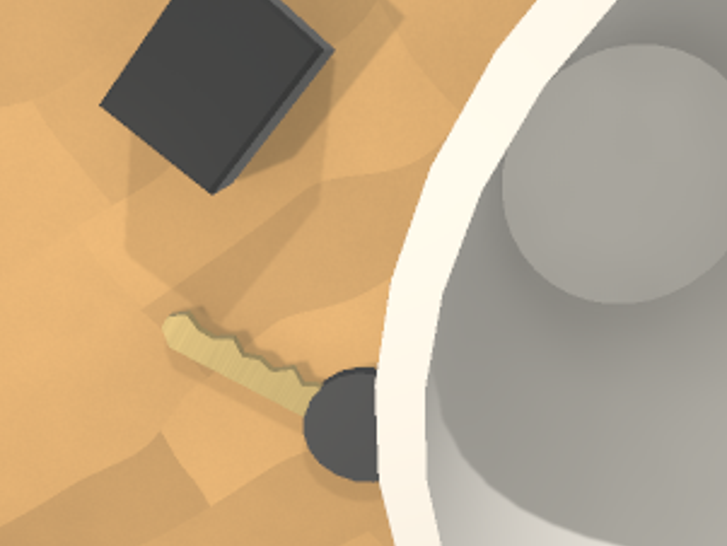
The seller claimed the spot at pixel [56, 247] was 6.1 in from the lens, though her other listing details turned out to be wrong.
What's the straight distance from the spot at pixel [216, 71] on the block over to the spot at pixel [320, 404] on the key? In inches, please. 2.6
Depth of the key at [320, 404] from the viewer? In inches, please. 5.8
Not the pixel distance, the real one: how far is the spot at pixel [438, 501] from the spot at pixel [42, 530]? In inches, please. 6
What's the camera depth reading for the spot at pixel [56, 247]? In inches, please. 5.8
